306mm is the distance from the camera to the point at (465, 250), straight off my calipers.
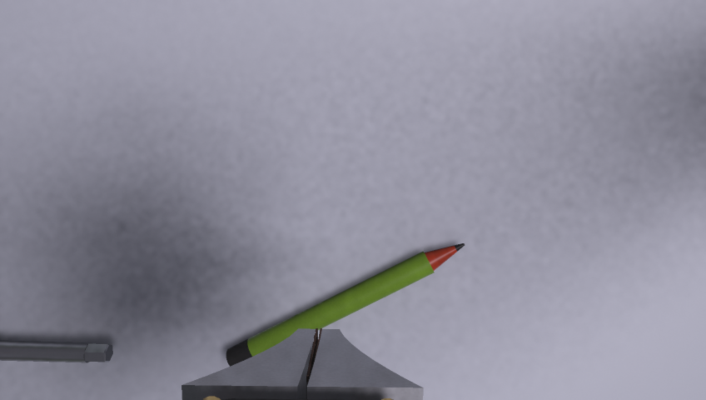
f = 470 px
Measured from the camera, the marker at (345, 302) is 296mm away.
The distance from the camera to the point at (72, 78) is 288mm.
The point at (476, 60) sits 287mm from the camera.
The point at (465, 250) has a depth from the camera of 306mm.
